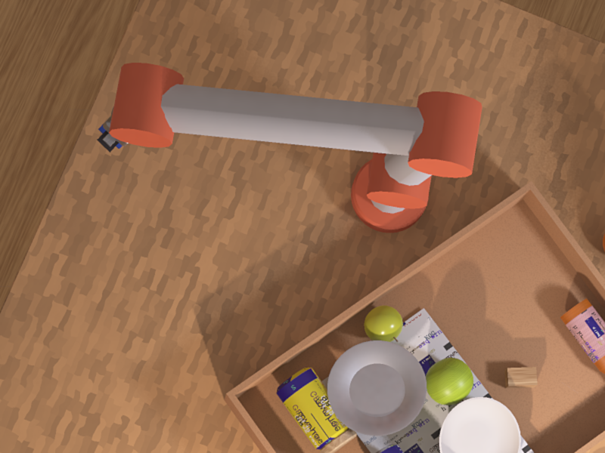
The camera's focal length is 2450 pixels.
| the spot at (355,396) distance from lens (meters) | 3.86 |
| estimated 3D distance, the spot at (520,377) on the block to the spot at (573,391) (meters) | 0.1 |
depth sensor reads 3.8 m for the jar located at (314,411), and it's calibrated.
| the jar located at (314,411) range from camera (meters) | 3.8 |
